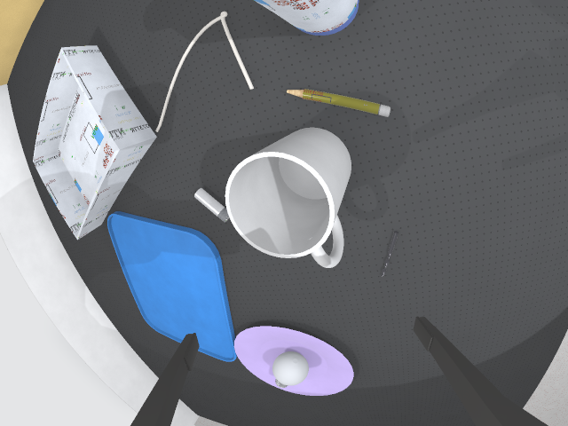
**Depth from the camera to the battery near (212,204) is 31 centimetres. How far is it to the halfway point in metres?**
0.155

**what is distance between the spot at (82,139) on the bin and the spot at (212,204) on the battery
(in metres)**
0.292

